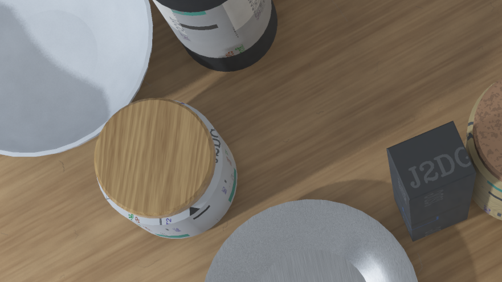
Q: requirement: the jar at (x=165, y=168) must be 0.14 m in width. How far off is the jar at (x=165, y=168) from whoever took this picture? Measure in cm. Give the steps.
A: Physical size ≈ 8.8 cm
Opposite edges: (114, 209), (214, 129)
Size in pixels = sqrt((214 - 114)^2 + (209 - 129)^2) = 128 px
Focal length ≈ 1310 px
Depth = focal length * physical size / size in pixels = 1310 * 8.8 / 128 = 90.1 cm
